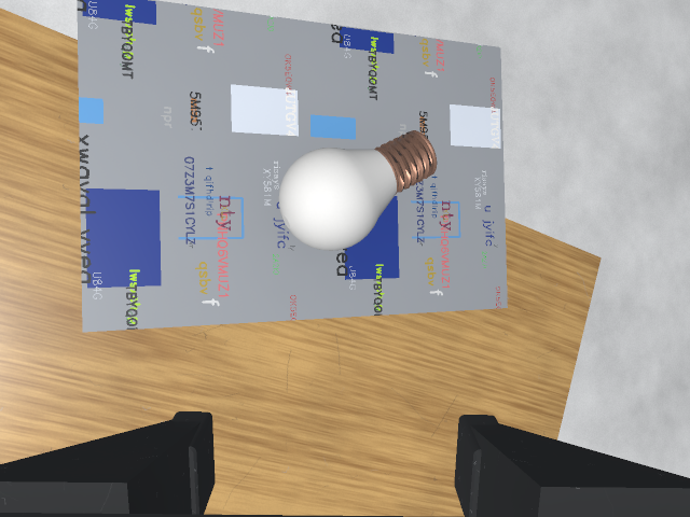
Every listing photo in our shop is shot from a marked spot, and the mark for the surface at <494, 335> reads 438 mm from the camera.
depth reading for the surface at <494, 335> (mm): 438
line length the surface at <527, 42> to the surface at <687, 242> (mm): 248
